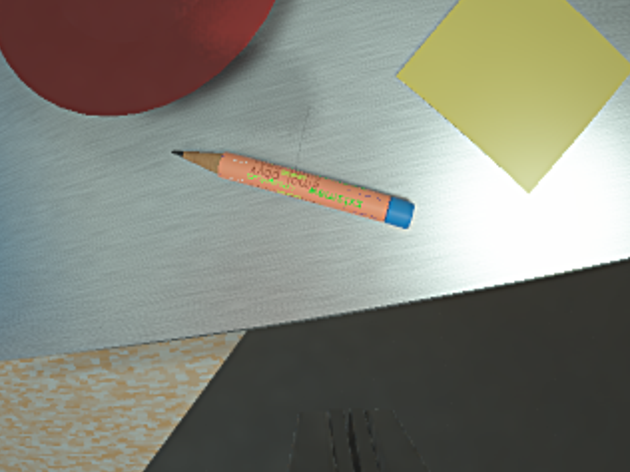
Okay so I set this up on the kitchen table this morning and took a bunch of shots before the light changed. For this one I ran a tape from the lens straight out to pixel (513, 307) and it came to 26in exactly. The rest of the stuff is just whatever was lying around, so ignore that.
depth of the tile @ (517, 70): 8in
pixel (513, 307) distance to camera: 26in
